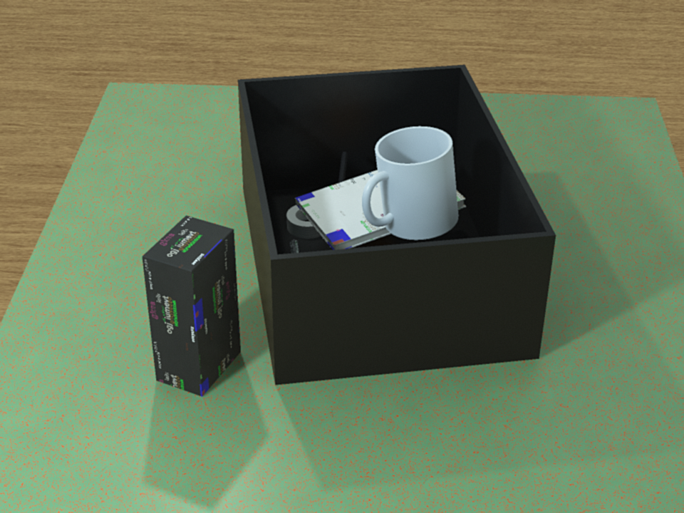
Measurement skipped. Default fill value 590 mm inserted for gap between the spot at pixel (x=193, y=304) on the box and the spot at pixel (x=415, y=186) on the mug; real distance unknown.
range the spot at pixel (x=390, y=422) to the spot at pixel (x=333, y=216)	276 mm
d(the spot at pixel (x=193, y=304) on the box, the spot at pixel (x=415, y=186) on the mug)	282 mm
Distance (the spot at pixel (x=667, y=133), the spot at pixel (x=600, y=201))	228 mm
